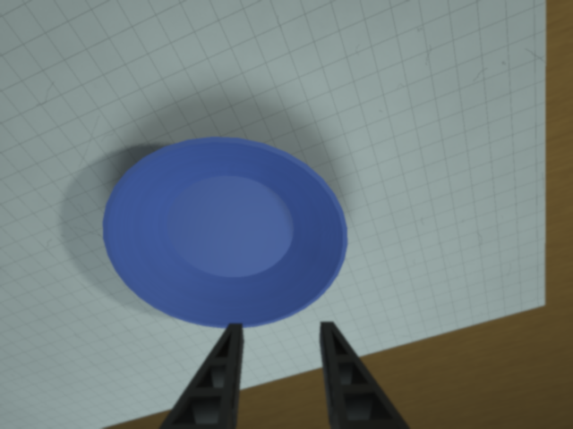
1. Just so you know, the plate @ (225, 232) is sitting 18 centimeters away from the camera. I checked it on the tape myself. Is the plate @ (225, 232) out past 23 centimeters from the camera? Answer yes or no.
No
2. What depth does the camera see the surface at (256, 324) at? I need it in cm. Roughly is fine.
20 centimeters
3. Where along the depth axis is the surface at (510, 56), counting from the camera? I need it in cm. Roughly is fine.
14 centimeters
